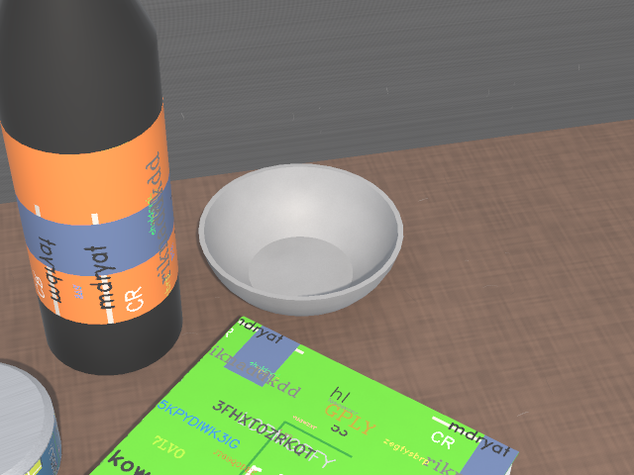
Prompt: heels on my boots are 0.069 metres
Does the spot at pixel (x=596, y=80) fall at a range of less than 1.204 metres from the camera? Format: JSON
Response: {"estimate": true}

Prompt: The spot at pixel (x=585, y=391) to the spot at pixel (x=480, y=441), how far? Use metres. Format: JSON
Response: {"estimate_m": 0.09}

